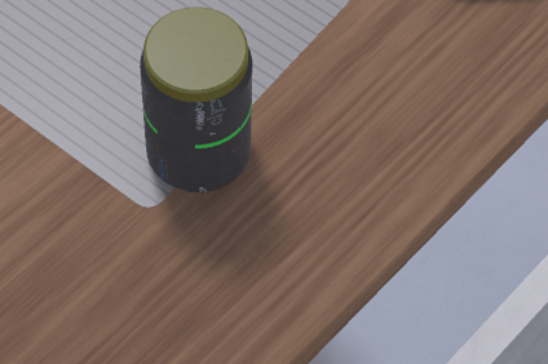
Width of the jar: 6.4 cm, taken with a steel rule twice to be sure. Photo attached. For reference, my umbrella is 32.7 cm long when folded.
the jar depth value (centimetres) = 99.4
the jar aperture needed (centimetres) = 6.4
